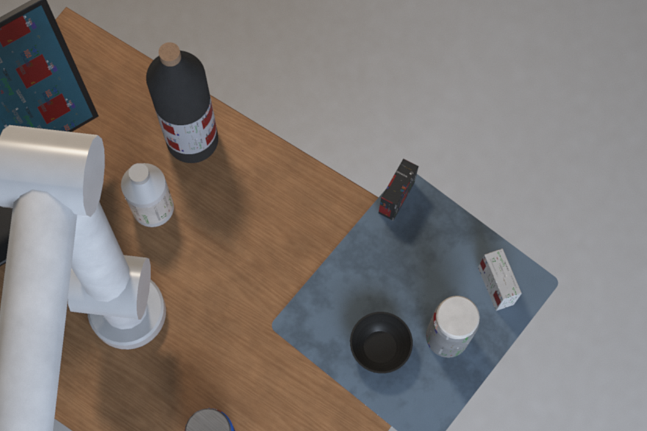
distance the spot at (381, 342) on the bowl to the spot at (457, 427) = 3ft.
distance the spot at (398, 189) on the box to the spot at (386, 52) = 4ft.
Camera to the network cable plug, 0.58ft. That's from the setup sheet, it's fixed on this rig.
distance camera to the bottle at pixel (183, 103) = 5ft.
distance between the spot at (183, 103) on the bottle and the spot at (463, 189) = 4ft.
